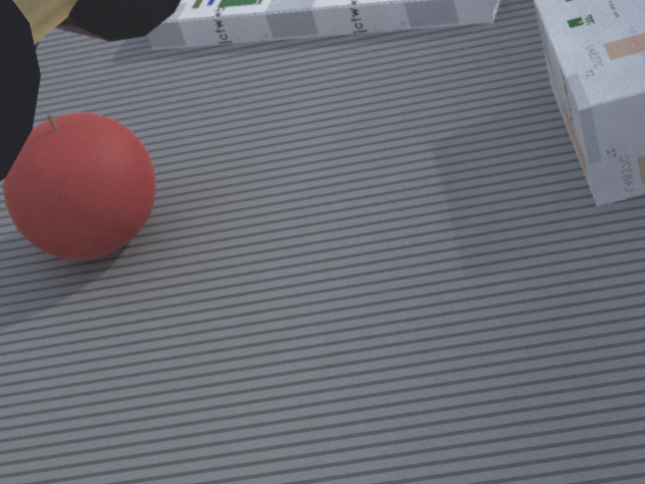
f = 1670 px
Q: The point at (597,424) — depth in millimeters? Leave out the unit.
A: 735
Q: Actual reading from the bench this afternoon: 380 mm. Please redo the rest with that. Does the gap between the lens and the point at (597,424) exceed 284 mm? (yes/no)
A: yes
